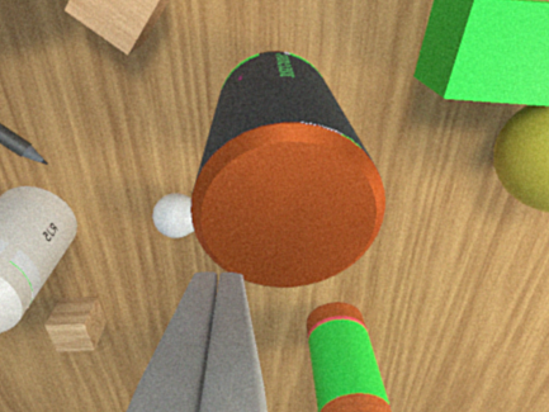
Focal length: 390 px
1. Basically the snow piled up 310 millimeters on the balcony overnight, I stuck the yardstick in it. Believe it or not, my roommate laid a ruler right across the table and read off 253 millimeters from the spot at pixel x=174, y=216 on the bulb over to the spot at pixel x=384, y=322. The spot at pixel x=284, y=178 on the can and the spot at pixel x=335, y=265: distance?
Around 50 millimeters
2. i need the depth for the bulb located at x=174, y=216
Around 296 millimeters
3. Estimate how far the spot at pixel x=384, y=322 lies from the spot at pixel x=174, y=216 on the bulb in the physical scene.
253 millimeters
